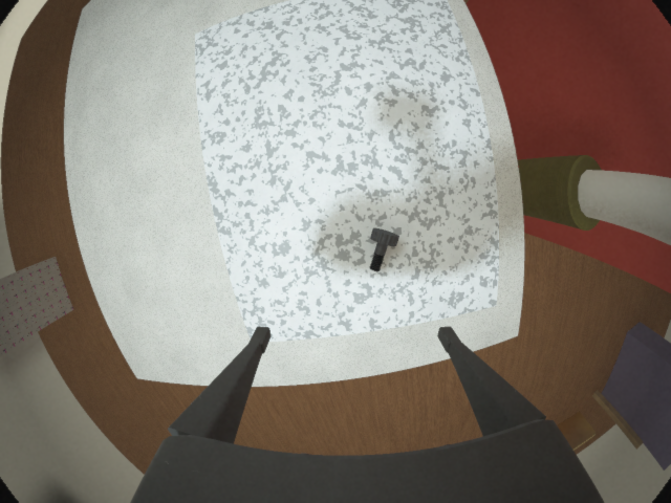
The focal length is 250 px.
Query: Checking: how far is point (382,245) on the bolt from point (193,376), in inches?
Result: ~12.3 in
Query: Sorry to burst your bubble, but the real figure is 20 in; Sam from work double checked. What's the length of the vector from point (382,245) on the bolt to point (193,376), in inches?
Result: 20 in
